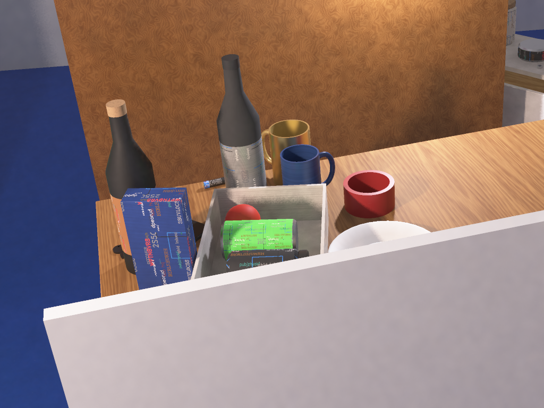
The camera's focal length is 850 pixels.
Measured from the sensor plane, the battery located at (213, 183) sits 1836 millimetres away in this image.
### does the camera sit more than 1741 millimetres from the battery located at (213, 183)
Yes.

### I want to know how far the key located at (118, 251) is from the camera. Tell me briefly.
The camera is separated from the key located at (118, 251) by 1654 millimetres.

